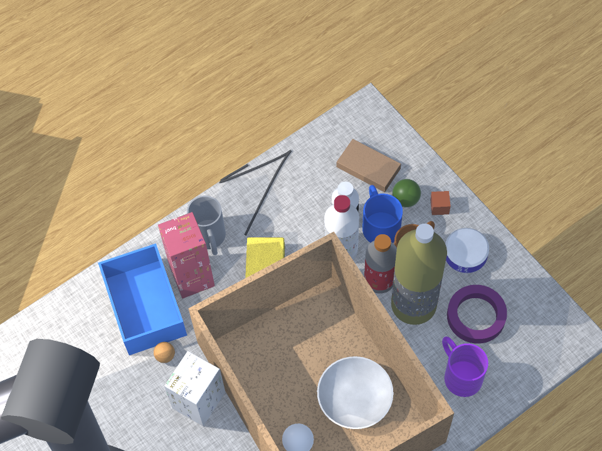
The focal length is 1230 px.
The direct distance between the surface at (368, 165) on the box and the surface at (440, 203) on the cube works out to 17 cm.
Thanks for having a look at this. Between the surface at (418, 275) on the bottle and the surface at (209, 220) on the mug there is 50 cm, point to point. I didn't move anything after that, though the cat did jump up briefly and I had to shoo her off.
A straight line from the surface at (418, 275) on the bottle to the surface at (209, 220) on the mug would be 50 cm long.
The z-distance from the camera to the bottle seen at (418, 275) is 212 cm.
